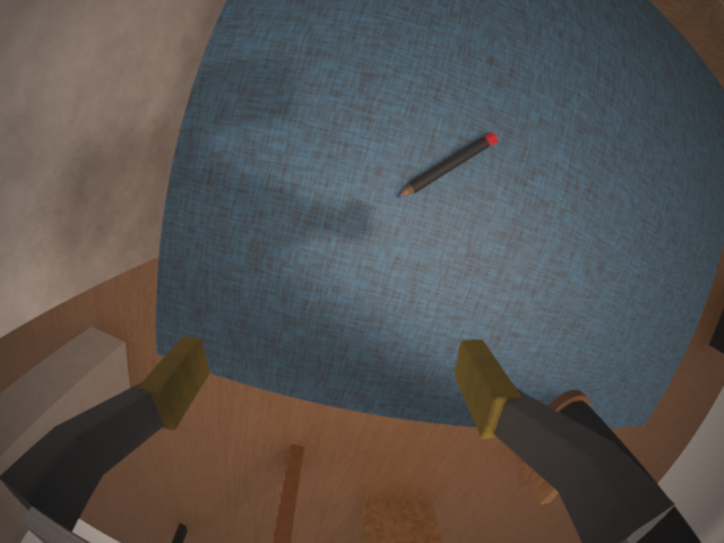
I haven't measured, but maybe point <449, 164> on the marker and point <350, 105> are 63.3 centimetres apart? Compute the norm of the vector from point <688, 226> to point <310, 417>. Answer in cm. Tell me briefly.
150.2 centimetres

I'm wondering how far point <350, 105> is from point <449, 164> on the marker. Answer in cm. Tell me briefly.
I'd say 11.2 centimetres.

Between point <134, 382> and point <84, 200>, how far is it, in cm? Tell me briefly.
I'd say 138.8 centimetres.

